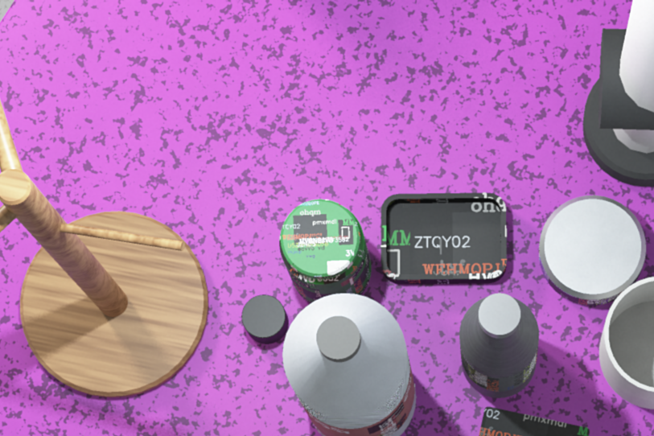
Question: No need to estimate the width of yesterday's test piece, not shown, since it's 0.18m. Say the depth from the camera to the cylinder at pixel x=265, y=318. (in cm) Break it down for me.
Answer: Physical size ≈ 3.4 cm
Opposite edges: (245, 329), (284, 309)
Apparent size = √((284 - 245)² + (329 - 309)²) = 44 px
Focal length ≈ 2550 px
Depth = focal length · physical size / apparent size = 2550 · 3.4 / 44 = 197.0 cm
